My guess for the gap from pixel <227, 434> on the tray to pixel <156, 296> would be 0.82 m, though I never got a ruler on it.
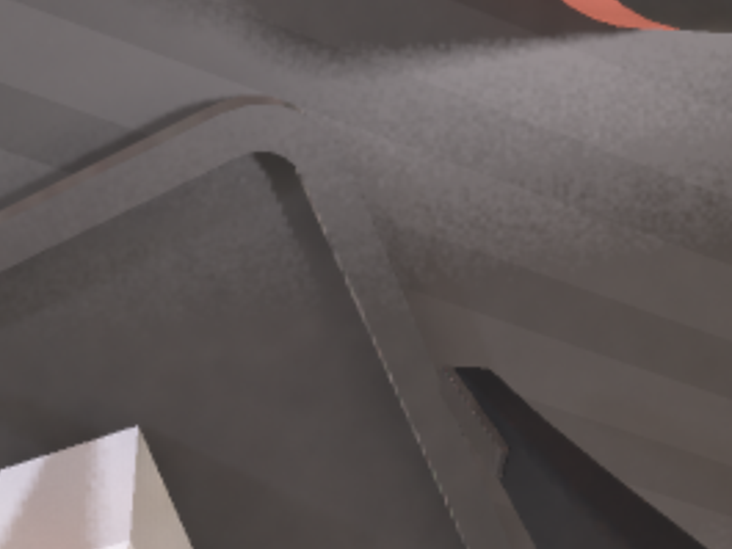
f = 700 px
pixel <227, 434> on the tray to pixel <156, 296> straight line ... 0.033 m
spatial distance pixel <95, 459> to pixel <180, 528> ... 0.027 m
